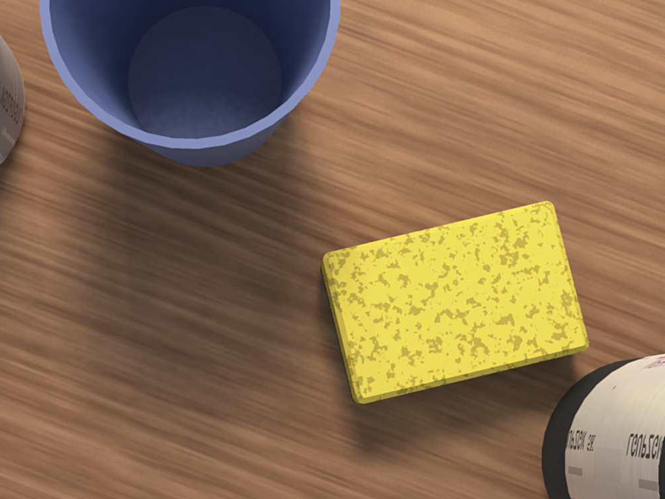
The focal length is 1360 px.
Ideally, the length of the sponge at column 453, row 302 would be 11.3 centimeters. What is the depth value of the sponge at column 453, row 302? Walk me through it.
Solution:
Actual size: about 8.6 cm
Edge pixels: (335, 330), (571, 274)
Apparent size = sqrt((571 - 335)^2 + (330 - 274)^2) = 243 px
Distance = focal length * actual size / apparent size = 1360 * 8.6 / 243 = 48.1 cm
